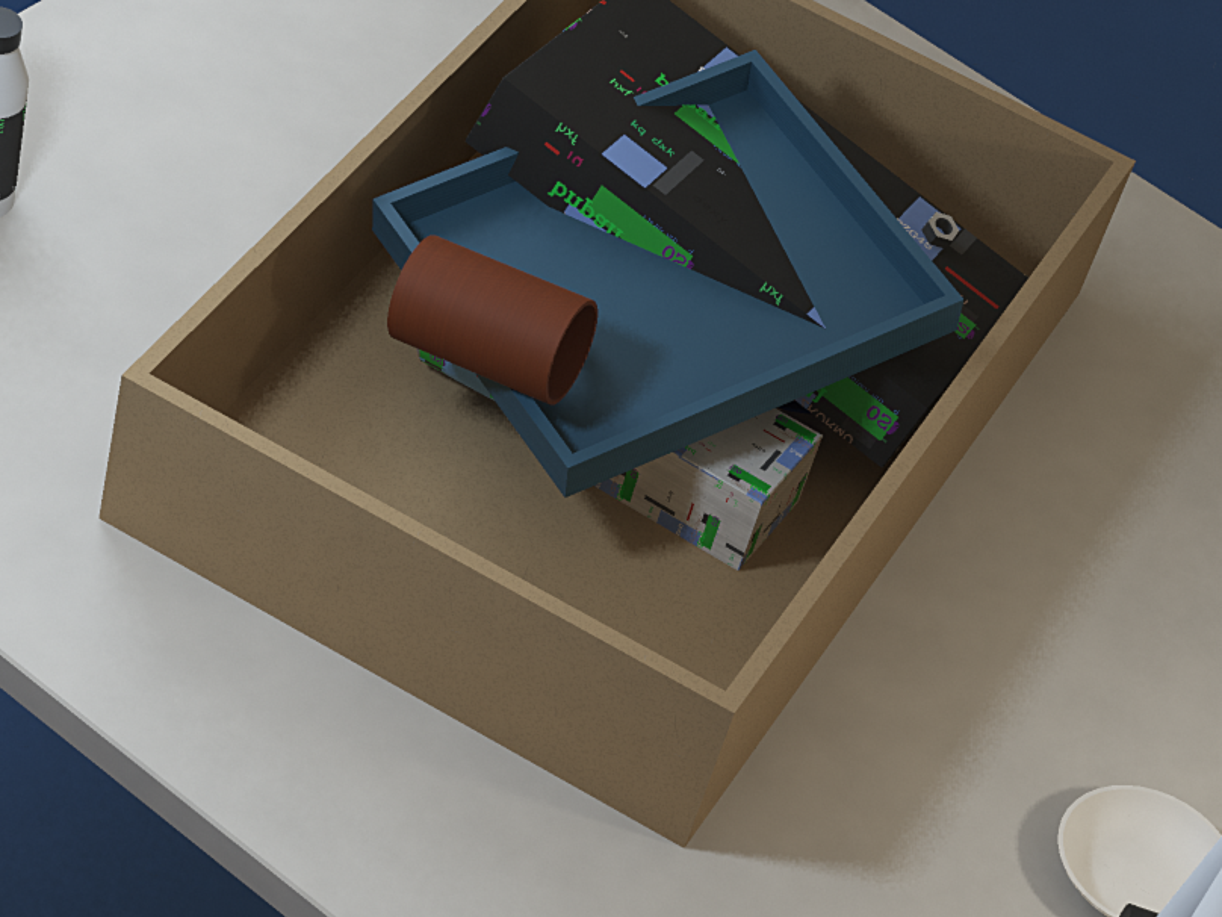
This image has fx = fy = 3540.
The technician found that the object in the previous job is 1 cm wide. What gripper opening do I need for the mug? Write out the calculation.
Depth ≈ 207.7 cm
Edge pixels: (470, 370), (513, 268)
Size in the image = √((513 − 470)² + (370 − 268)²) = 111 px
Real size = depth × size in the image ÷ focal length = 207.7 × 111 ÷ 3540 = 6.5 cm
